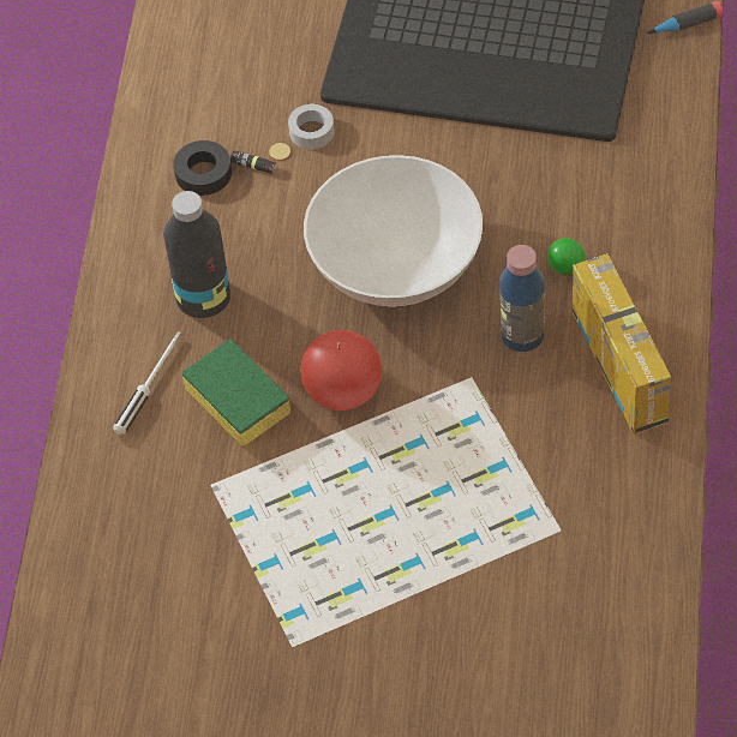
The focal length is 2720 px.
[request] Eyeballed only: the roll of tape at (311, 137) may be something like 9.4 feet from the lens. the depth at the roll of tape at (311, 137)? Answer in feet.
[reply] 9.9
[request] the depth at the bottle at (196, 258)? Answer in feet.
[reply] 9.3
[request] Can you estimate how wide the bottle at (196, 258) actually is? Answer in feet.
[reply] 0.2
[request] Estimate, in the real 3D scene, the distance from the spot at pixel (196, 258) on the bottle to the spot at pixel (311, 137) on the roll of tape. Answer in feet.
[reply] 0.9
